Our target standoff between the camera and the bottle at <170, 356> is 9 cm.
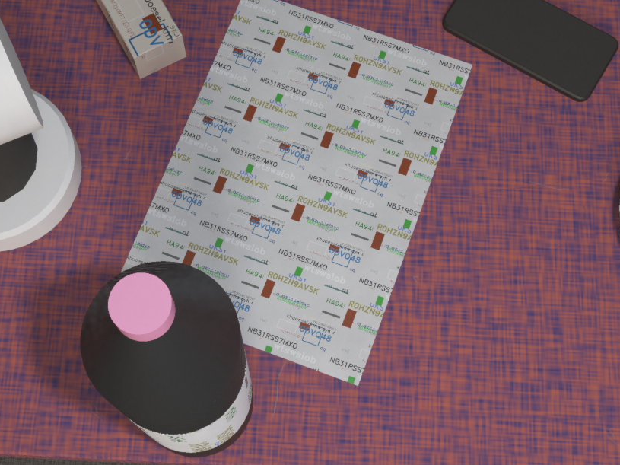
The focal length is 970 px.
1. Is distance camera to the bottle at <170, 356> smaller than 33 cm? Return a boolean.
False
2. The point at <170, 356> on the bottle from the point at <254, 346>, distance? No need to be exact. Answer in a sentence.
It comes to 28 cm.
